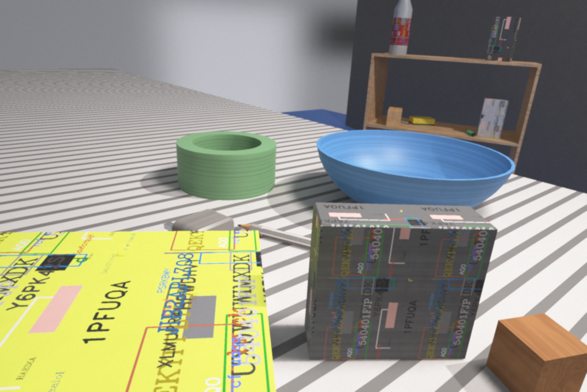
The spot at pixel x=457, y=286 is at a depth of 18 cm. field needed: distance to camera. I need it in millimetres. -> 180
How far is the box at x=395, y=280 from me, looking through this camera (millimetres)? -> 177
